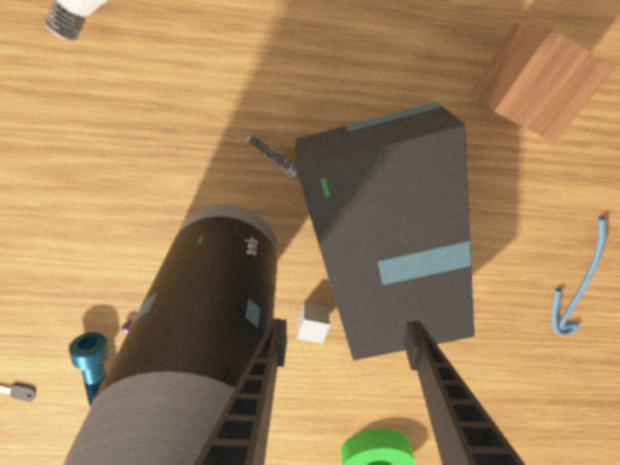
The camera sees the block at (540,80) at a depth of 17.7 centimeters.
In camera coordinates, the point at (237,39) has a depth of 19.5 centimeters.
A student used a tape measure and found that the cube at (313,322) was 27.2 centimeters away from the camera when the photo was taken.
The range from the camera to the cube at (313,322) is 27.2 centimeters.
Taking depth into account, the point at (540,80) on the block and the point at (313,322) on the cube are 19.3 centimeters apart.
